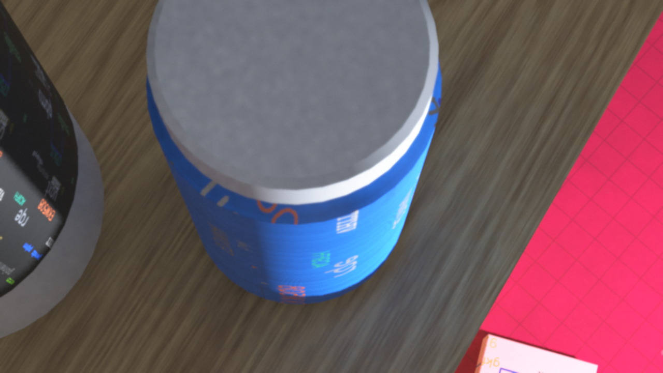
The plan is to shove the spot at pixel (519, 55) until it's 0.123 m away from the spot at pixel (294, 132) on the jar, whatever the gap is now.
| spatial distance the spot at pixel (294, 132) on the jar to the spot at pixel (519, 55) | 0.162 m |
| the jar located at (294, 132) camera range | 0.222 m |
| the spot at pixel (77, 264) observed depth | 0.333 m |
